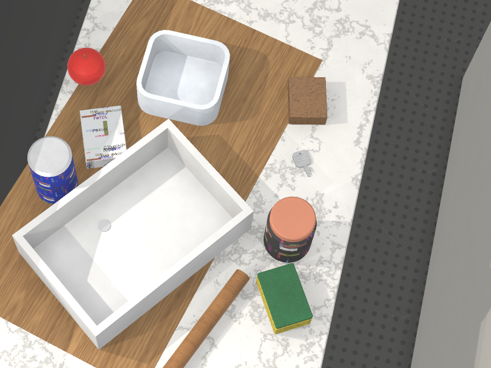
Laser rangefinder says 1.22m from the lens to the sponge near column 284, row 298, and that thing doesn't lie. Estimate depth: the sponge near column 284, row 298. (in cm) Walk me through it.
Depth = 122.0 cm, as given
Answer: 122.0 cm
